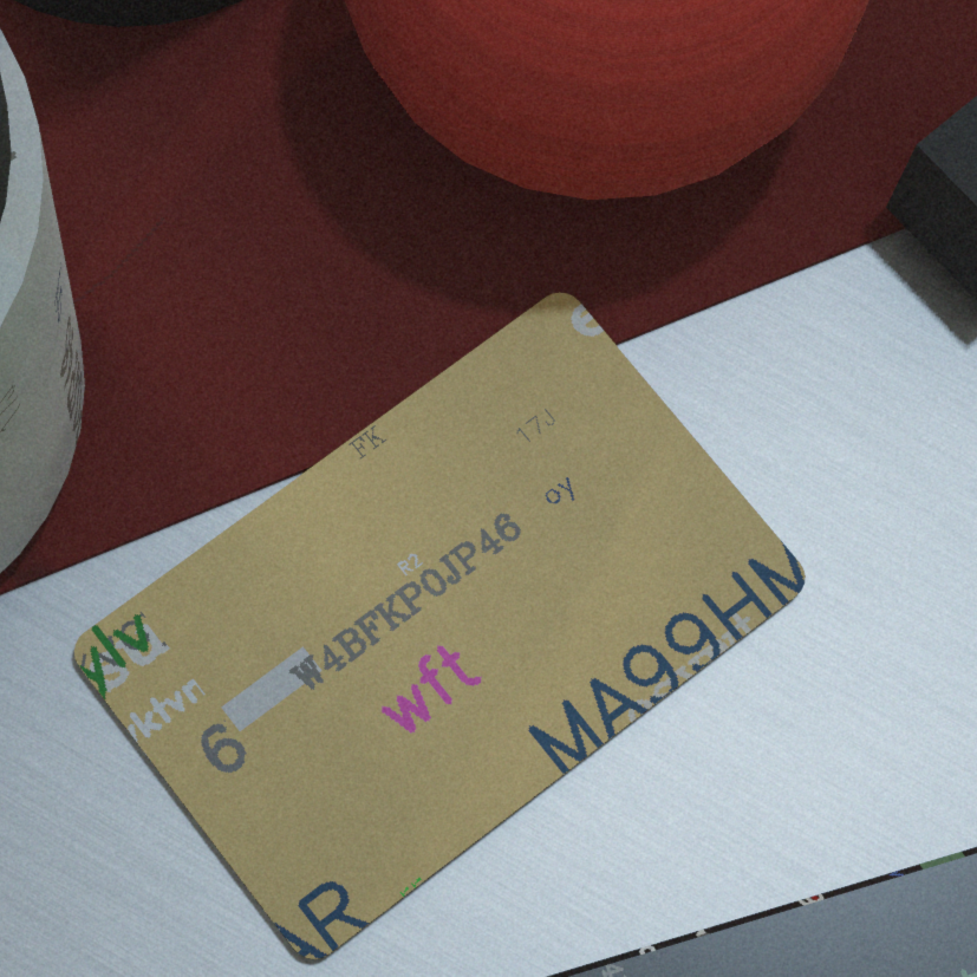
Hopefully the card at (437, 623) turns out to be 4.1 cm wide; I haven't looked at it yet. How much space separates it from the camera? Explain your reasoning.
True span ≈ 5.4 cm
Endpoints: (321, 460), (561, 775)
Apparent span = √((561 - 321)² + (775 - 460)²) = 396 px
Focal length ≈ 2960 px
Distance = focal length × true span / apparent span = 2960 × 5.4 / 396 = 40.4 cm
